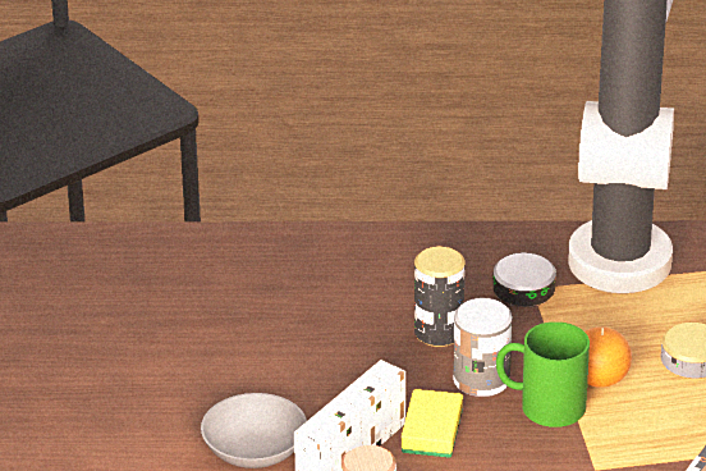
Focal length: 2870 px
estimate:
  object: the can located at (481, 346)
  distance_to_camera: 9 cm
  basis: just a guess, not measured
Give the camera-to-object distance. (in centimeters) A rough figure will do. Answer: 367 cm.
